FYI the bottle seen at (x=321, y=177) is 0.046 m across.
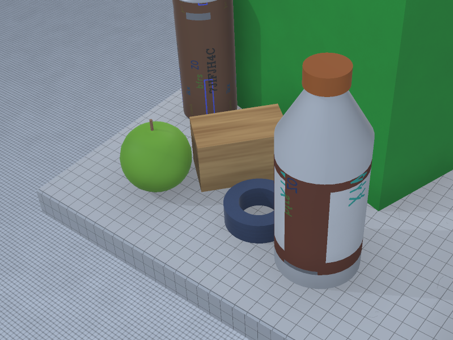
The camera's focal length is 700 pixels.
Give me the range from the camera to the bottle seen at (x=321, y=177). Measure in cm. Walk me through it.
True size = 4.6 cm (as stated)
Endpoints: (274, 170), (370, 170)
Apparent size = 370 - 274 = 96 px
Distance from the camera = focal length * true size / apparent size = 700 * 4.6 / 96 = 33.5 cm
